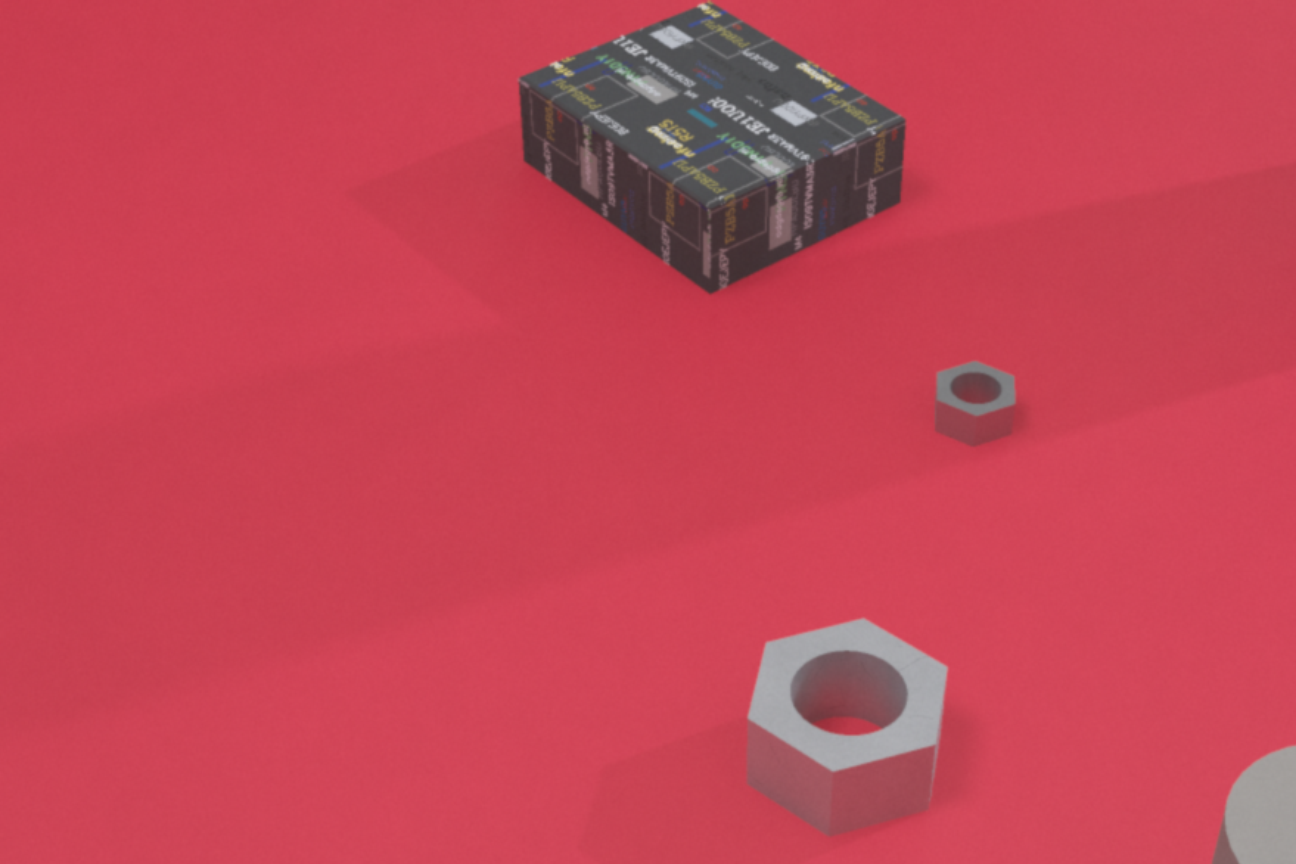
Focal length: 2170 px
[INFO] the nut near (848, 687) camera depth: 18.2 inches
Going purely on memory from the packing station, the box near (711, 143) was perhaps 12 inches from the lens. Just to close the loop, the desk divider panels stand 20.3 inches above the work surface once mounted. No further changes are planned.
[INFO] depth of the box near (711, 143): 23 inches
